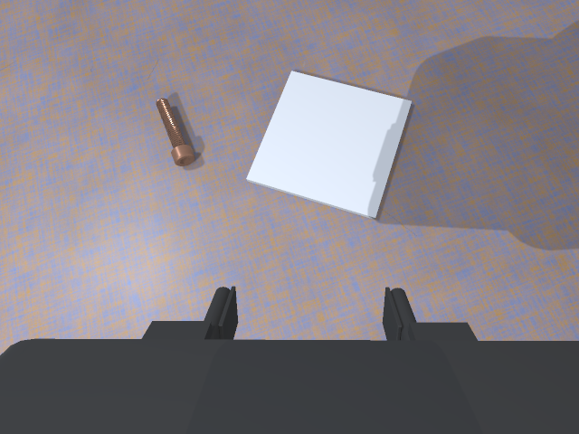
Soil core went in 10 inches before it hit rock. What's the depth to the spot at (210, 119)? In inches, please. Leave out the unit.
10
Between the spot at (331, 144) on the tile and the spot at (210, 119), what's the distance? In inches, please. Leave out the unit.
3
